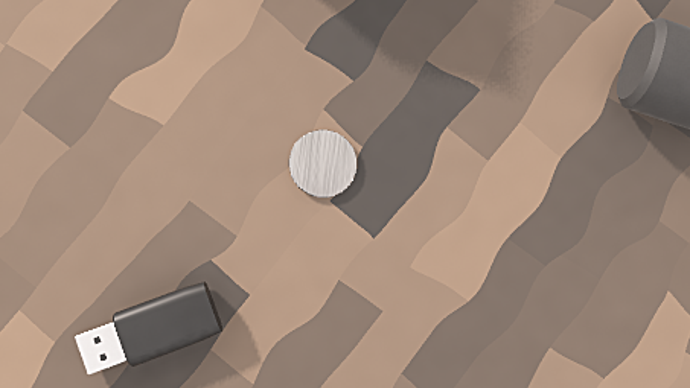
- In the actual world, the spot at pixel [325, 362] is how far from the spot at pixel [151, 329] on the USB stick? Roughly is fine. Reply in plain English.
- I get 5 cm.
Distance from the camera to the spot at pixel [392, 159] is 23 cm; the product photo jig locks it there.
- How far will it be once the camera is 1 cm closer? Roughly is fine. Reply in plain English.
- That comes to 22 cm.
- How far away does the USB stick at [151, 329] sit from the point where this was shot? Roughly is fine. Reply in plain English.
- Depth: 21 cm.
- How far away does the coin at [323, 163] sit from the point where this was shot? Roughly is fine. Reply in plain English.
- It's 23 cm away.
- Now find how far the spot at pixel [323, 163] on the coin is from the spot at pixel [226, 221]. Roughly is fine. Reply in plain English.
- I get 4 cm.
